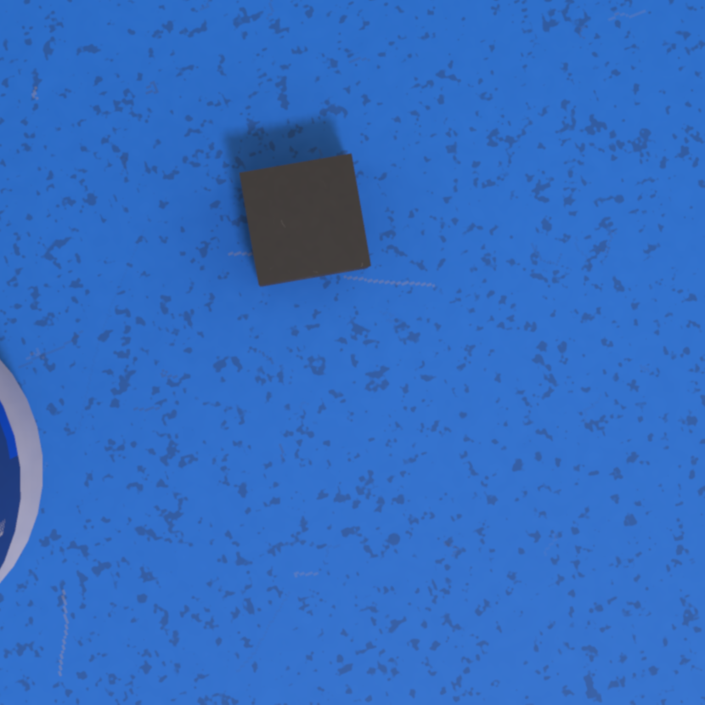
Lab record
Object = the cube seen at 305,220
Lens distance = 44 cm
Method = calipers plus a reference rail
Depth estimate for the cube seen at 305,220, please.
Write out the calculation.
Depth = 44.0 cm, as given
No estimate is needed, so the answer is 44.0 cm.
